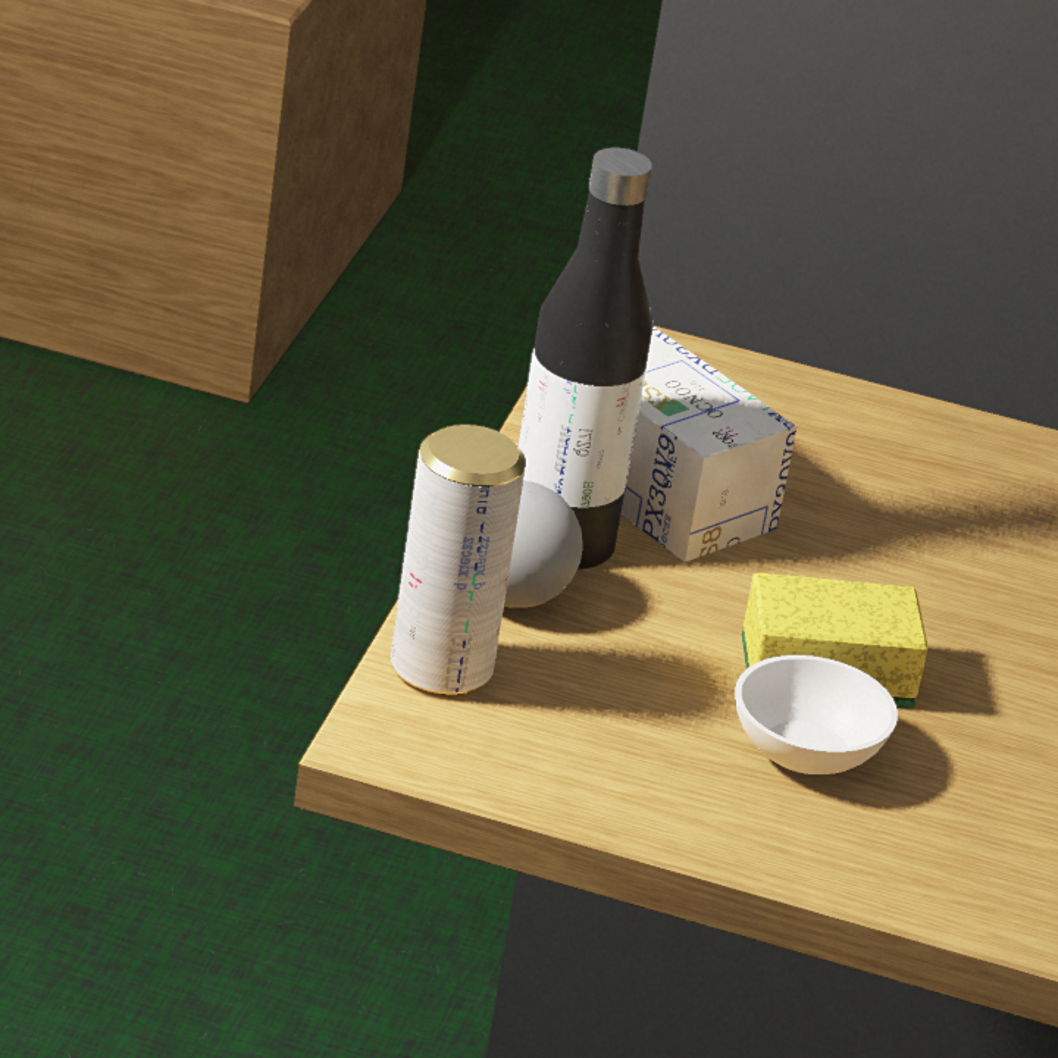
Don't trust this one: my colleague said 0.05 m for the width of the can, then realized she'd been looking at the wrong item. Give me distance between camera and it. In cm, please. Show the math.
Real size ~ 5.2 cm
Opposite edges: (406, 553), (509, 567)
Apparent size = sqrt((509 - 406)**2 + (567 - 553)**2) = 104 px
Focal length ~ 4030 px
Distance = focal length * real size / apparent size = 4030 * 5.2 / 104 = 201.5 cm
